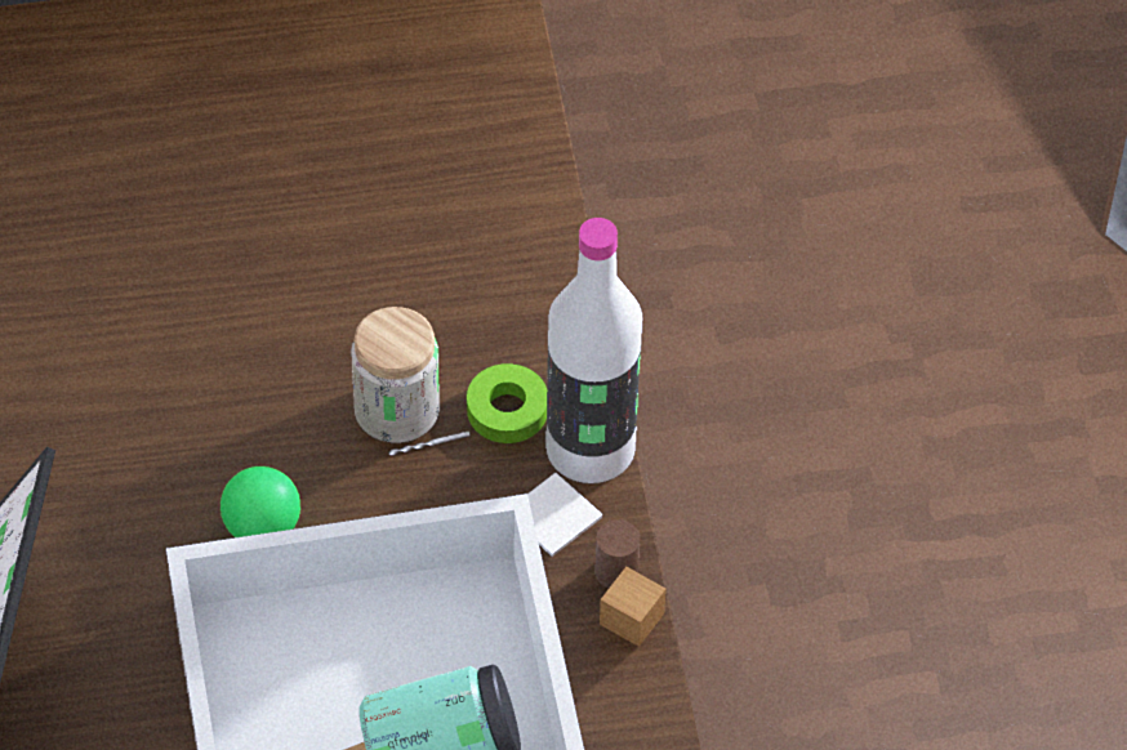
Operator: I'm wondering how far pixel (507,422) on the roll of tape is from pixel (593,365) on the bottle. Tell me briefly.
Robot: roughly 0.18m
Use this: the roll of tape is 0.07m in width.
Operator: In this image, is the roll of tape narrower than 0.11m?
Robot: yes
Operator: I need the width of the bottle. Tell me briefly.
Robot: 0.08m wide.
